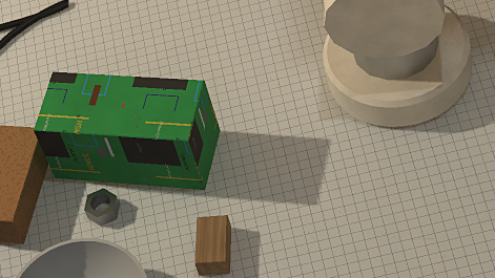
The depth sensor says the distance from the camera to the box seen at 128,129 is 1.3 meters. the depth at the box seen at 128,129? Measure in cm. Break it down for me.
Depth = 130.0 cm (as stated)
So the depth is 130.0 cm.
